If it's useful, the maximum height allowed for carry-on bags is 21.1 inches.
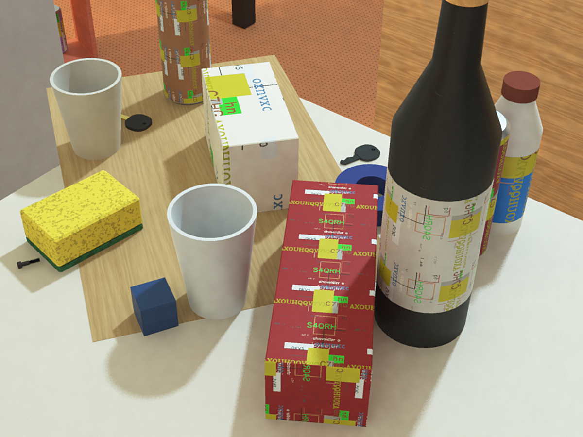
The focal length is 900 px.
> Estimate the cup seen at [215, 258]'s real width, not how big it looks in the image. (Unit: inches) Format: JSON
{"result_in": 2.4}
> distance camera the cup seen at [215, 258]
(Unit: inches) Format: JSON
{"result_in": 26.7}
